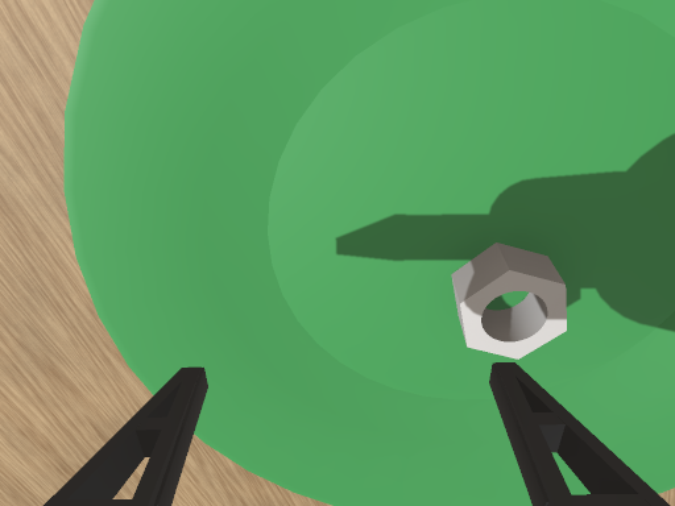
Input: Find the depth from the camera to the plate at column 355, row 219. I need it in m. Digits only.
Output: 0.161
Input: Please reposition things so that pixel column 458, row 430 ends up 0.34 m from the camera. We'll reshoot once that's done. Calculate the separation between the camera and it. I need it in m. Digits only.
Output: 0.205
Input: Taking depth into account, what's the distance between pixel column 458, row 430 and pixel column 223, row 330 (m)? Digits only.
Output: 0.106
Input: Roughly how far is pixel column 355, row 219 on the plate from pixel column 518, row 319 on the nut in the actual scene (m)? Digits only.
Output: 0.067
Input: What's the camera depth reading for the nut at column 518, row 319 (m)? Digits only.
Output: 0.171
